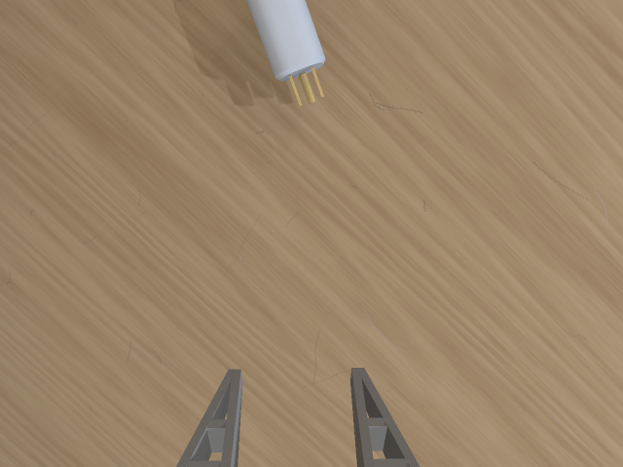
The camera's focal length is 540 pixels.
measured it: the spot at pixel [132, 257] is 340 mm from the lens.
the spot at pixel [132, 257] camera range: 340 mm
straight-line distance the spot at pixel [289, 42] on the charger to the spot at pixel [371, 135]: 73 mm
